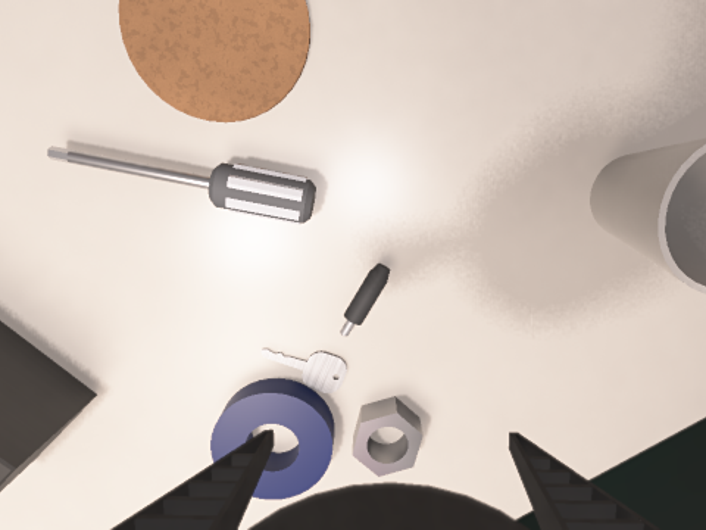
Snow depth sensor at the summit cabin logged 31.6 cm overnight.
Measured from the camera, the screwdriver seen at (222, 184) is 25.5 cm away.
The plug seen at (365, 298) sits 28 cm from the camera.
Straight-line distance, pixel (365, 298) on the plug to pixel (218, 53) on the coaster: 15 cm.
